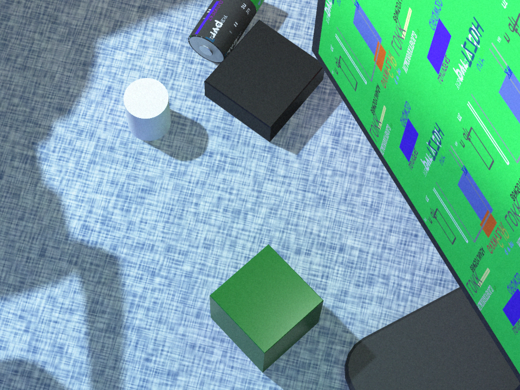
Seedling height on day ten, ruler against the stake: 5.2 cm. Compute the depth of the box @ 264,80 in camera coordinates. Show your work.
Real span ≈ 6.5 cm
Opposite edges: (230, 51), (297, 108)
Span in the image = √((297 − 230)² + (108 − 51)²) = 88 px
Focal length ≈ 1260 px
Depth = focal length × real span / span in the image = 1260 × 6.5 / 88 = 93.1 cm
